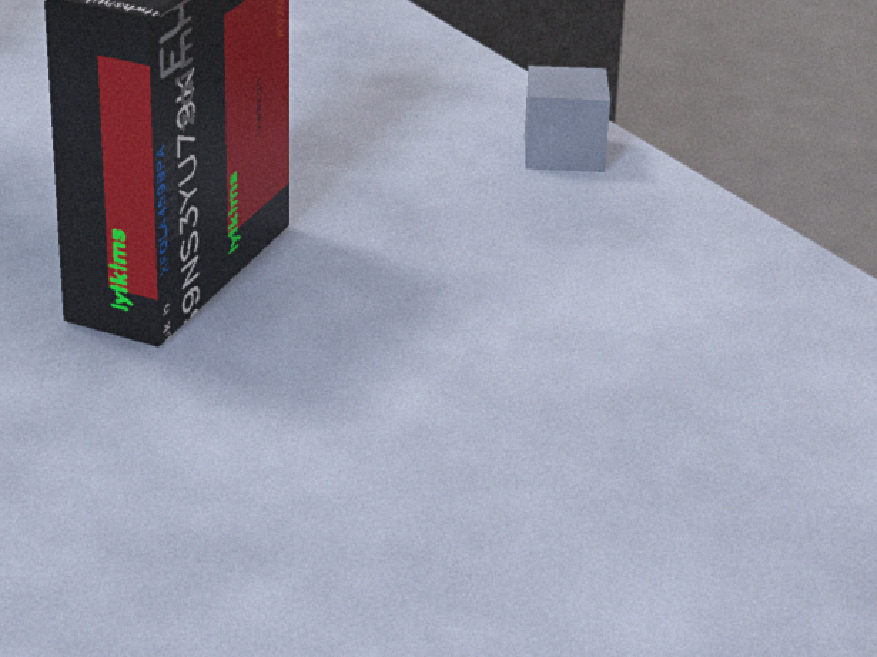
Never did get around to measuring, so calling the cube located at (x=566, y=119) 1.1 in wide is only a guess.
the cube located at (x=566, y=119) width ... 0.9 in
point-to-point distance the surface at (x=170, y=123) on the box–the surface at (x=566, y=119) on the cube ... 5.5 in
